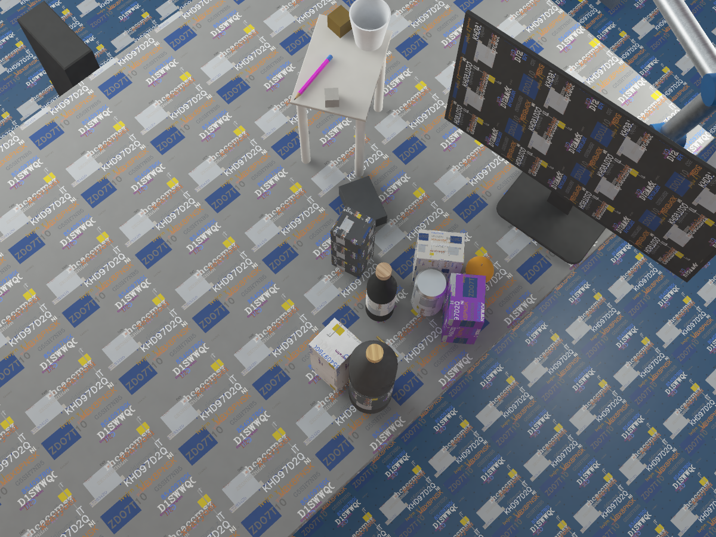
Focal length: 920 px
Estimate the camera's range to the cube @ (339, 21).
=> 1.82 m
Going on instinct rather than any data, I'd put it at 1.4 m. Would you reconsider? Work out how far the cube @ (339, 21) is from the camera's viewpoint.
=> 1.82 m
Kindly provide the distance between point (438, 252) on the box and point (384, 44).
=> 0.43 m
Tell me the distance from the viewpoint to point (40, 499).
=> 1.79 m
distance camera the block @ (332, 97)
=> 1.77 m
